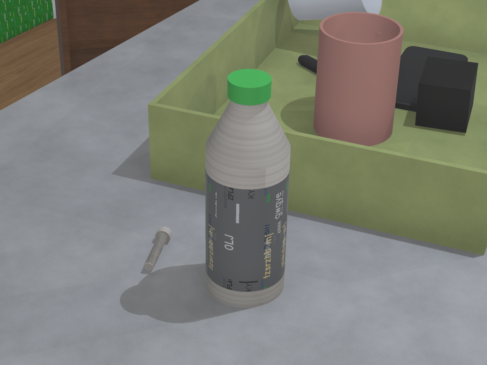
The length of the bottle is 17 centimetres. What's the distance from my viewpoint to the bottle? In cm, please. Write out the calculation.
Real span = 17.0 cm, as given
Edge pixels: (247, 69), (247, 307)
Apparent span = 307 − 69 = 238 px
Focal length ≈ 980 px
Distance from the camera = focal length × real span ÷ apparent span = 980 × 17.0 ÷ 238 = 70.0 cm
